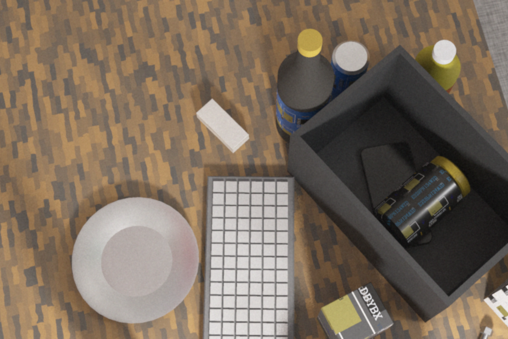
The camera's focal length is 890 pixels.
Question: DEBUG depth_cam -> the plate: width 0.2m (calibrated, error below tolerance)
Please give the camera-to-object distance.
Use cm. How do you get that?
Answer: Real size = 20.0 cm (from the question)
Opposite edges: (72, 260), (198, 260)
Size in pixels = 198 - 72 = 126 px
Depth = focal length × real size / size in pixels = 890 × 20.0 / 126 = 141.3 cm
